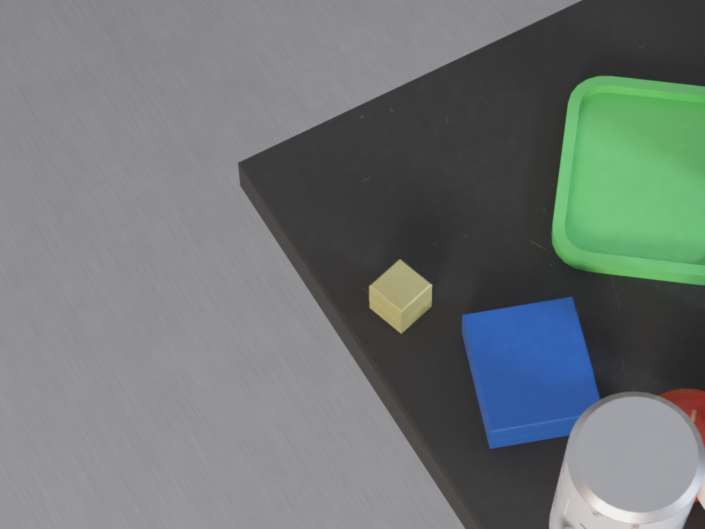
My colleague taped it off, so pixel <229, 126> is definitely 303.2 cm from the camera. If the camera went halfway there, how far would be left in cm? 151.6 cm
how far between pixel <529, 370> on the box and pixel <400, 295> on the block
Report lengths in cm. 10.3 cm
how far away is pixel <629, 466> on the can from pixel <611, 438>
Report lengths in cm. 1.8 cm
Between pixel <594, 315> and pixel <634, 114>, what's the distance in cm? 17.2 cm
